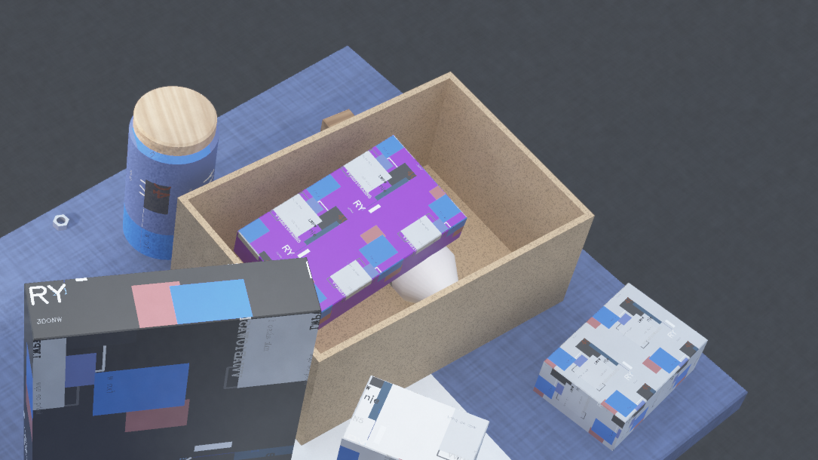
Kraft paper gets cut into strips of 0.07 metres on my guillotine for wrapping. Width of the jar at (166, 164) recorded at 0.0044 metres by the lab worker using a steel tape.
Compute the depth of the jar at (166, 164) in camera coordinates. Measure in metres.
about 1.57 metres
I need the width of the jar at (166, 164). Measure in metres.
That 0.0044 metres doesn't fit this picture. I'd estimate 0.07 metres.
